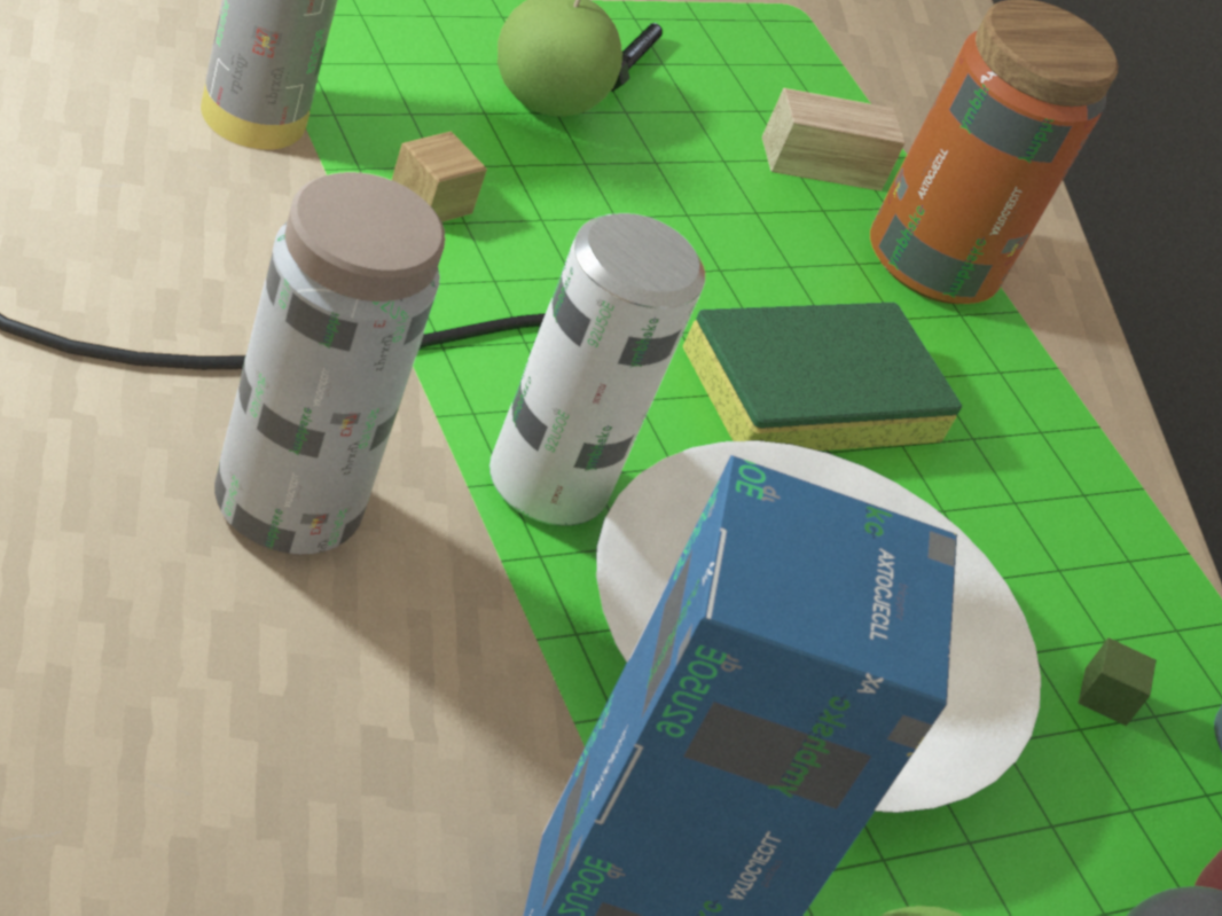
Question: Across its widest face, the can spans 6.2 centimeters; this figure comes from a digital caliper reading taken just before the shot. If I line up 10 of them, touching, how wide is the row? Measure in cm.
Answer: 62

